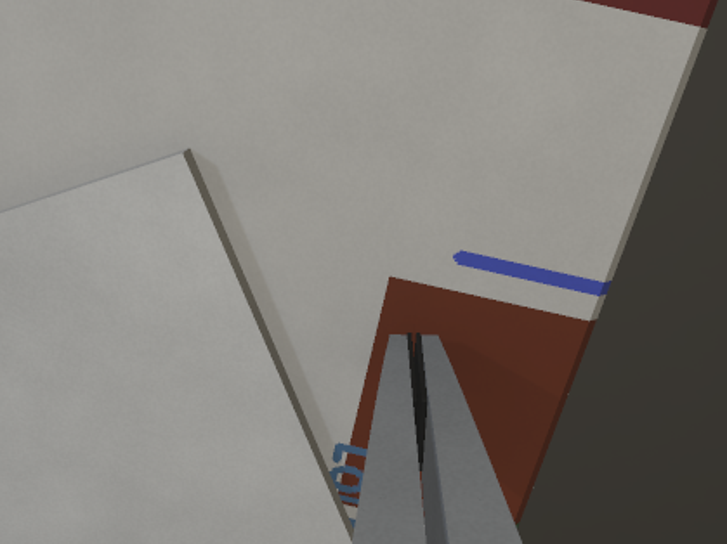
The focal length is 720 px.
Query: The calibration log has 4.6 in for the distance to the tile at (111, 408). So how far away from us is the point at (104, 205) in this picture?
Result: 4.1 in
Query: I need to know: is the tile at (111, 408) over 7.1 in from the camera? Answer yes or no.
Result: no
